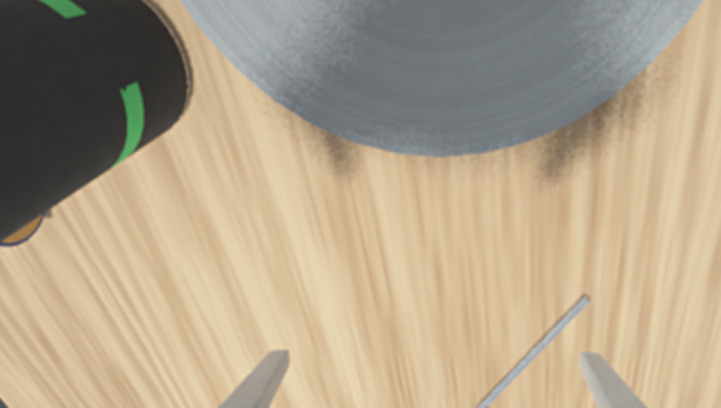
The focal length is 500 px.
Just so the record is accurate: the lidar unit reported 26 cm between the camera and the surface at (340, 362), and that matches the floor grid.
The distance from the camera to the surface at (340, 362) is 26 cm.
